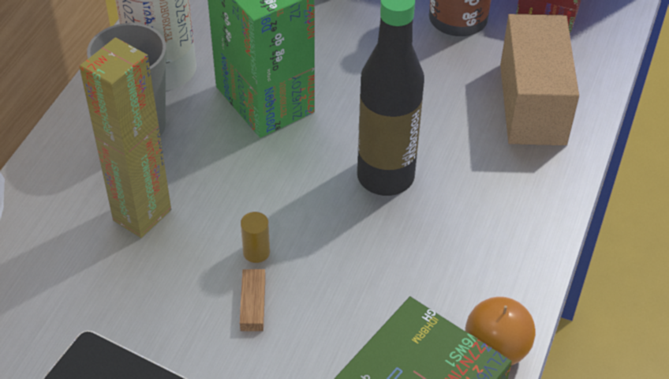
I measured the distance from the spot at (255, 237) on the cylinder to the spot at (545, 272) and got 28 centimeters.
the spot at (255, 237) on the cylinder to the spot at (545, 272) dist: 28 centimeters
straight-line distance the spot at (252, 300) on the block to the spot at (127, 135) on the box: 19 centimeters
